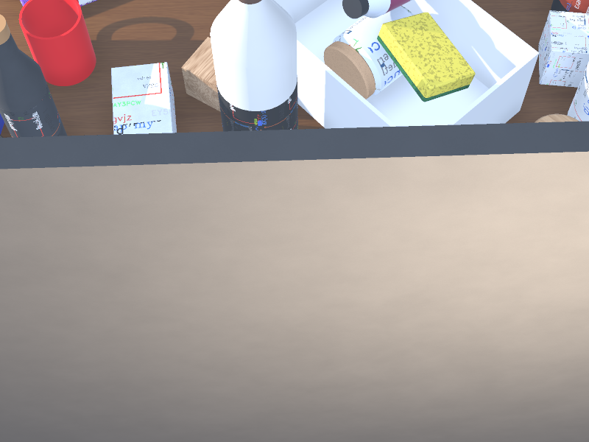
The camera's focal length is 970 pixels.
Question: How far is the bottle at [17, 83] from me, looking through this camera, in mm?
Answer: 1045mm

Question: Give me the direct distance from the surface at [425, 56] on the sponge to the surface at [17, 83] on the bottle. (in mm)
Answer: 456mm

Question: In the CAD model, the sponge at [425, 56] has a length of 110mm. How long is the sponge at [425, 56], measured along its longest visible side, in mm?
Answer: 110mm

